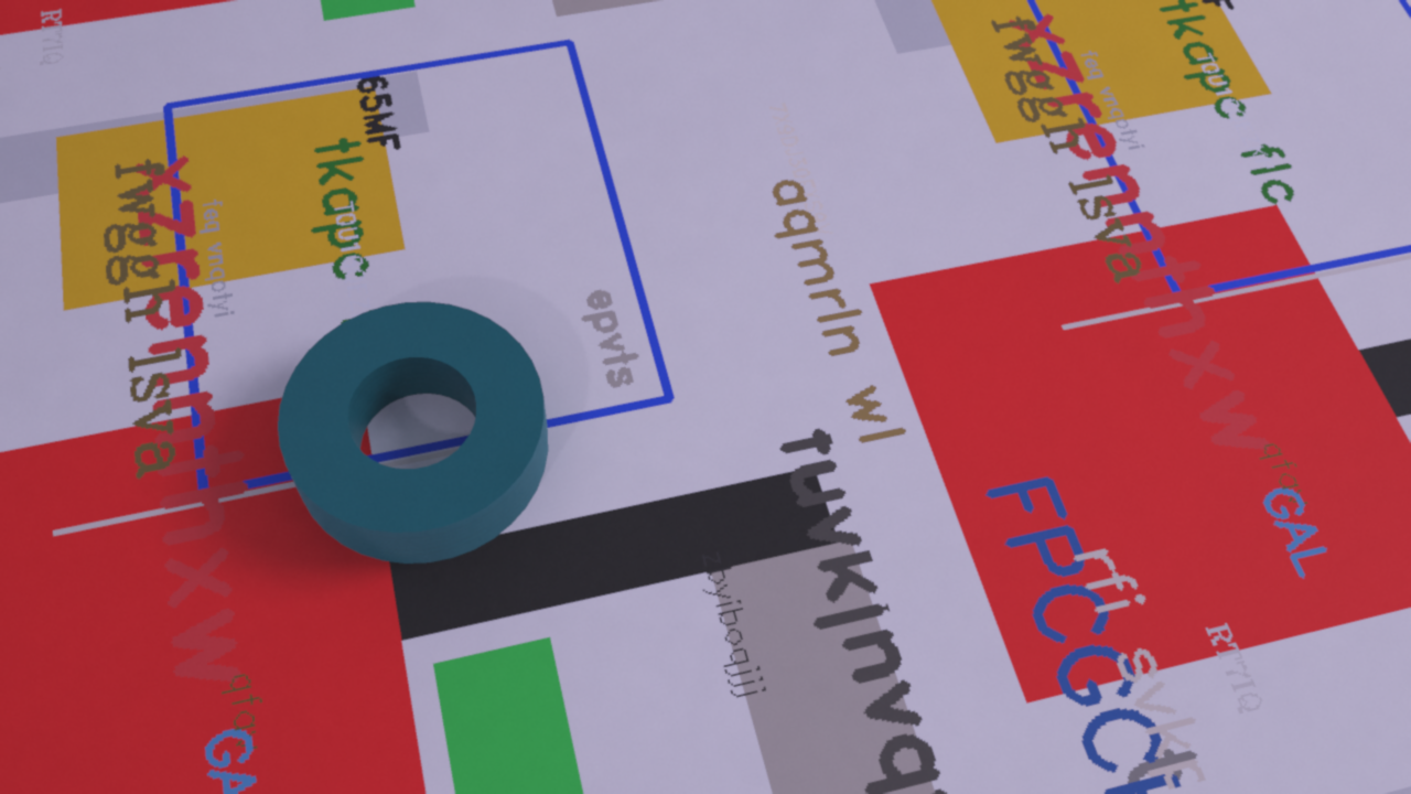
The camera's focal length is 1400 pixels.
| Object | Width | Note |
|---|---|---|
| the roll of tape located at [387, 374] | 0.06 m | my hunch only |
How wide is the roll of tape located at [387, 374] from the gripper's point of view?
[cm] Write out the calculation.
Distance from the camera ≈ 34.8 cm
Endpoints: (290, 474), (542, 390)
Size in the image = √((542 − 290)² + (474 − 390)²) = 266 px
True size = distance from the camera × size in the image / focal length = 34.8 × 266 / 1400 = 6.6 cm
